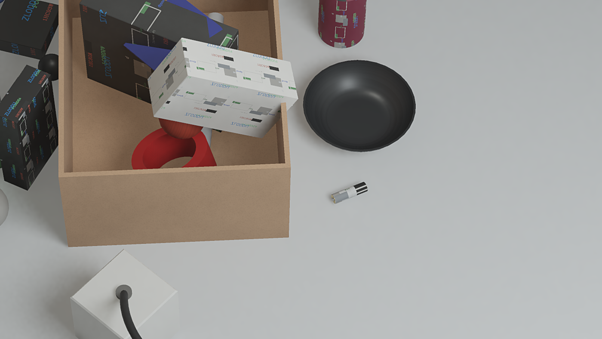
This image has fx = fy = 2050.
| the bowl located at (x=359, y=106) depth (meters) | 2.92 |
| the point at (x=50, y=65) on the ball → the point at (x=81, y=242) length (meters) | 0.29 |
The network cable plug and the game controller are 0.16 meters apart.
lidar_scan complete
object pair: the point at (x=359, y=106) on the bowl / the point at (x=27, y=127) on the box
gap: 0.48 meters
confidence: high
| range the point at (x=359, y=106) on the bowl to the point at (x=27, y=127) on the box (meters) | 0.48 |
